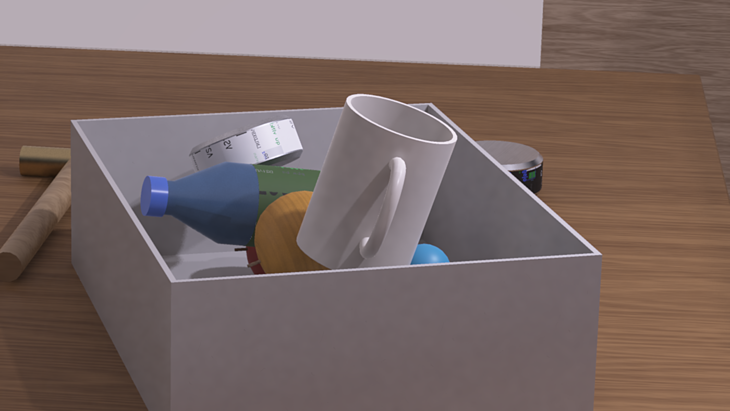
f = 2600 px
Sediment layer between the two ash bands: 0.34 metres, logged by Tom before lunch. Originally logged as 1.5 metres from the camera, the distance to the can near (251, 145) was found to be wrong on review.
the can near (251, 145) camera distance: 2 metres
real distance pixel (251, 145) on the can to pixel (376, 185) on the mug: 0.2 metres
